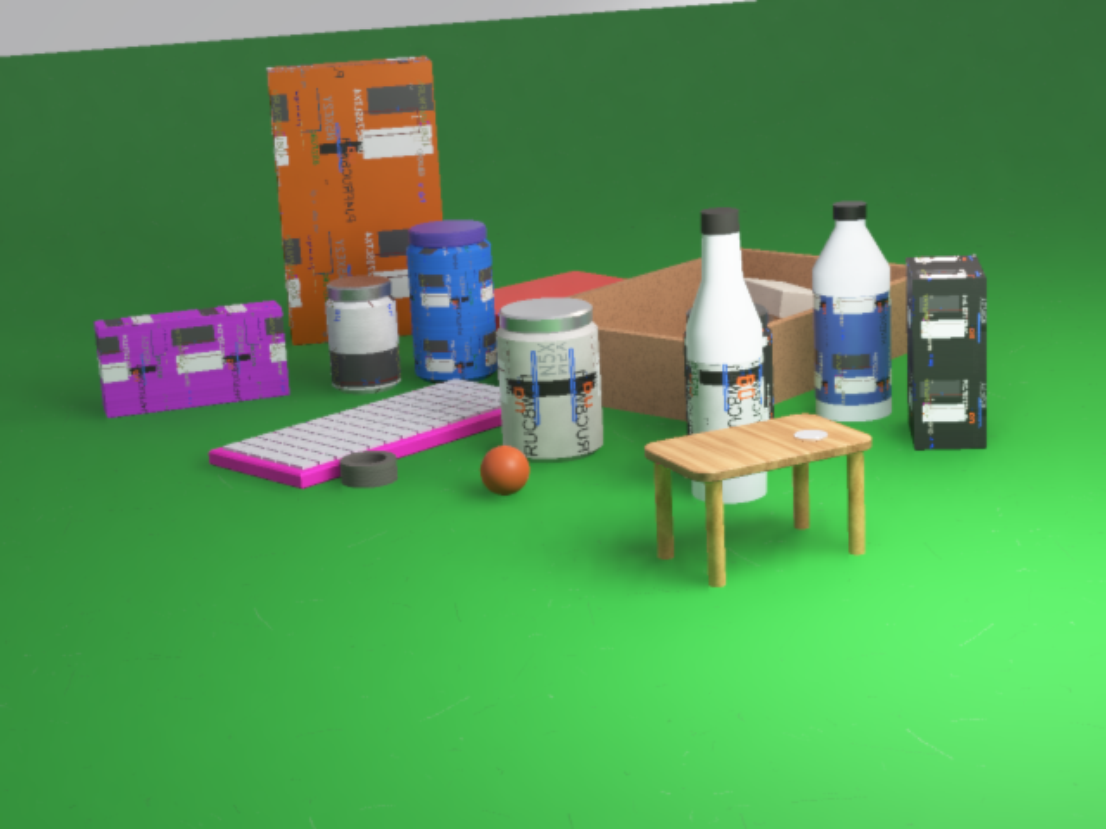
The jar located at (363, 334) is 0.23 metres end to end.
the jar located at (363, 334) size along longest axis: 0.23 metres
